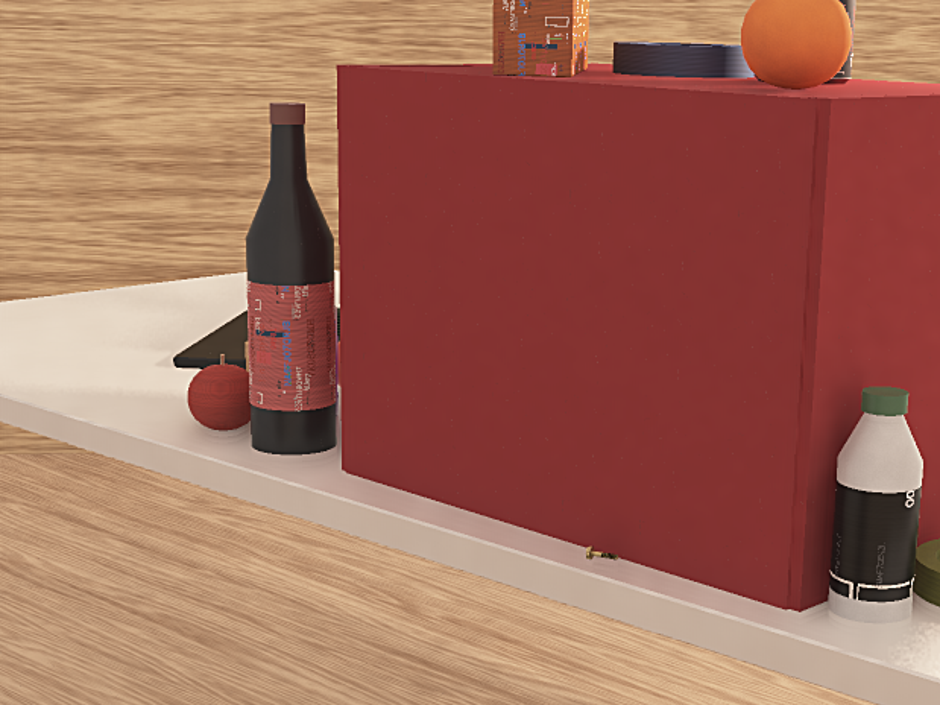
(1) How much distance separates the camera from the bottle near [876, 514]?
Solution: Close to 108.9cm.
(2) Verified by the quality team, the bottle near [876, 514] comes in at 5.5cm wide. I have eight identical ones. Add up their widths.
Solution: Going by the figure you gave, it's 44cm.
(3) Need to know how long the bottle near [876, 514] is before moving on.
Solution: 15.9cm.
